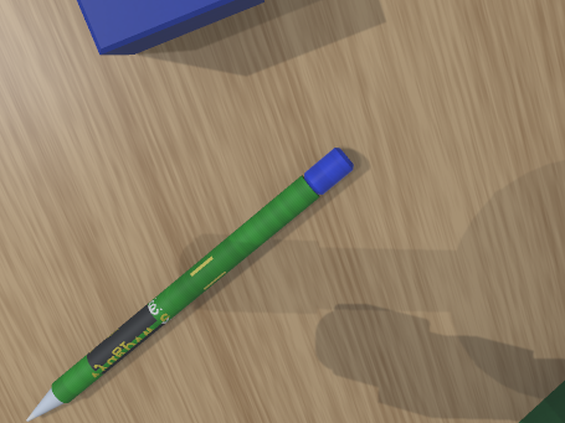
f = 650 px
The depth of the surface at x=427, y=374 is 19.8 centimeters.
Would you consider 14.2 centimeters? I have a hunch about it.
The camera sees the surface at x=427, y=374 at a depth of 19.8 centimeters.
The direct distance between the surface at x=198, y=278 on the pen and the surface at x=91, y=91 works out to 5.9 centimeters.
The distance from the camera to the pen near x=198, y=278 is 18.2 centimeters.
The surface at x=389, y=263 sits 18.9 centimeters from the camera.
